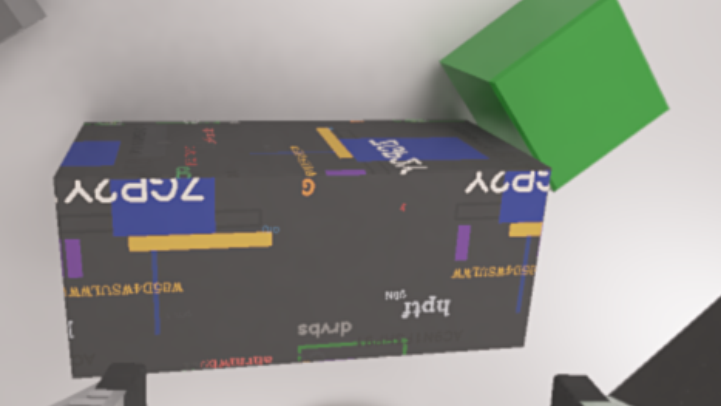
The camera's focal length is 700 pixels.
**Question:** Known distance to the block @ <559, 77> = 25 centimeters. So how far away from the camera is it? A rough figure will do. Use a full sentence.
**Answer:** The distance from the camera to the block @ <559, 77> is 25 centimeters.

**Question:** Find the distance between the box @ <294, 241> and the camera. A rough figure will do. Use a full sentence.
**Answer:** The distance between the lens and the box @ <294, 241> is 22 centimeters.

